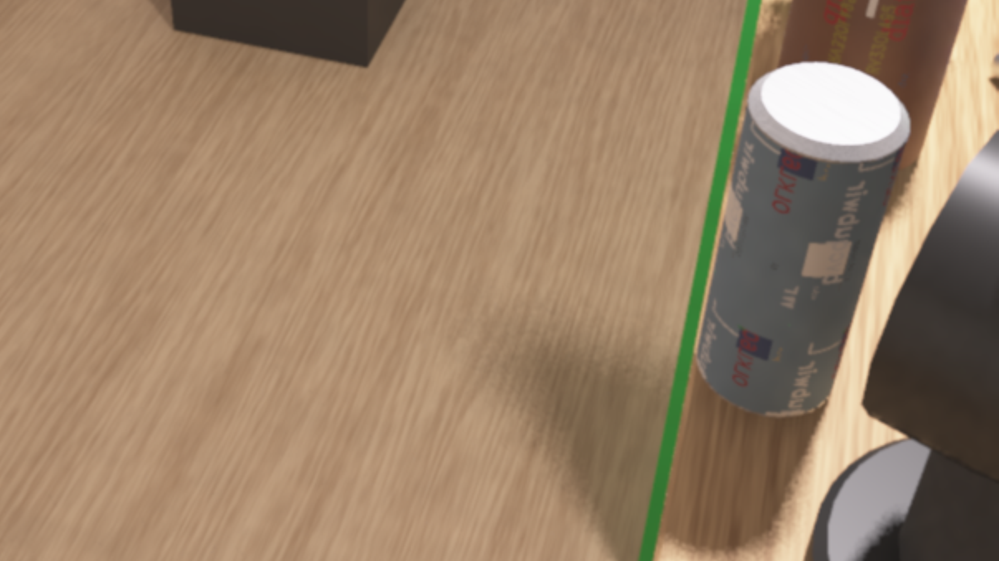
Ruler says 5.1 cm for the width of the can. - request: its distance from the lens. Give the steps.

Physical size ≈ 5.1 cm (given)
Edge pixels: (724, 218), (871, 261)
Size in the image = √((871 - 724)² + (261 - 218)²) = 153 px
Focal length ≈ 1410 px
Depth = focal length · physical size / size in the image = 1410 · 5.1 / 153 = 47.0 cm
